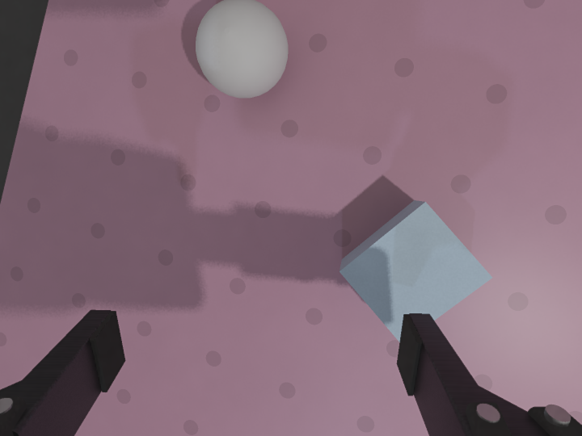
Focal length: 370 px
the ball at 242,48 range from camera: 14.3 centimetres
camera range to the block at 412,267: 14.7 centimetres
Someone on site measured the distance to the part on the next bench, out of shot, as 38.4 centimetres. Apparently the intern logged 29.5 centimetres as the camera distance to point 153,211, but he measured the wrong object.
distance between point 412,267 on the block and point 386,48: 10 centimetres
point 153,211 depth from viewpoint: 19.6 centimetres
